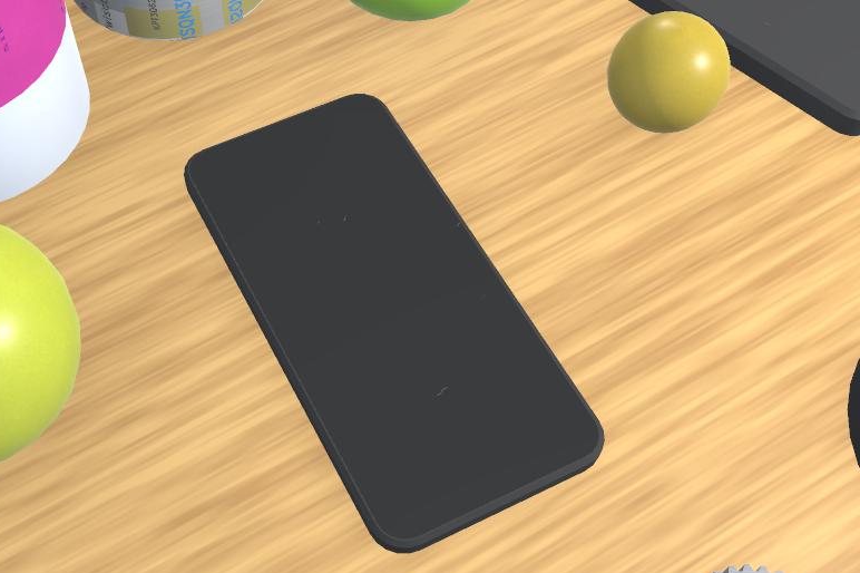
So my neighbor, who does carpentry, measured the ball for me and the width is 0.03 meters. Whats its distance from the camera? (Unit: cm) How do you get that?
Physical size ≈ 3.0 cm (from the question)
Edge pixels: (607, 71), (729, 71)
Apparent size = 729 - 607 = 122 px
Focal length ≈ 1090 px
Distance = focal length · physical size / apparent size = 1090 · 3.0 / 122 = 26.8 cm
